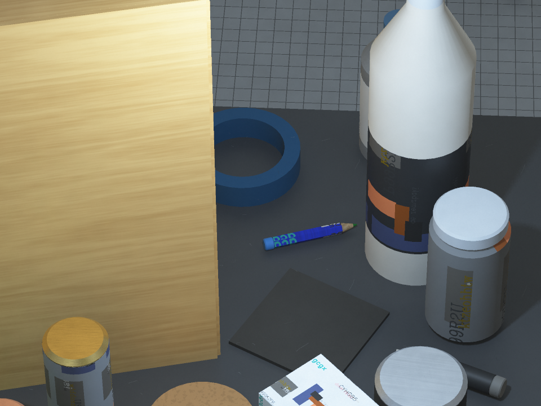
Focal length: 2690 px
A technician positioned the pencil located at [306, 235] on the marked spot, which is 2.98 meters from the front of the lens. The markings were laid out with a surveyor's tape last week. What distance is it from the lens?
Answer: 2.98 meters
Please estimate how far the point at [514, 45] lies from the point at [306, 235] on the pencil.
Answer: 2.02 meters
